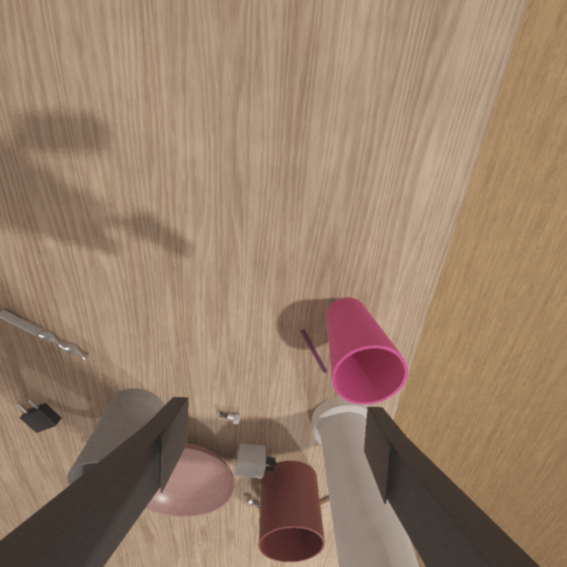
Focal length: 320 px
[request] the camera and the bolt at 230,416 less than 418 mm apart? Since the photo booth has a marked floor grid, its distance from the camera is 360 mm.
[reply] yes
